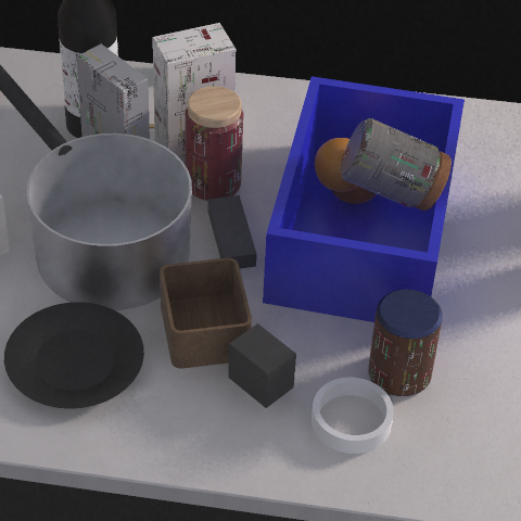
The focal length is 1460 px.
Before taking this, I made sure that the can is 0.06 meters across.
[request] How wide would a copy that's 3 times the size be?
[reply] 0.18 meters
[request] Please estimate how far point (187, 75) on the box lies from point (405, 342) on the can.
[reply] about 0.39 meters
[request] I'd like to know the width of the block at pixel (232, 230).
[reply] about 0.04 meters
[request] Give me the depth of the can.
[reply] about 1.34 meters
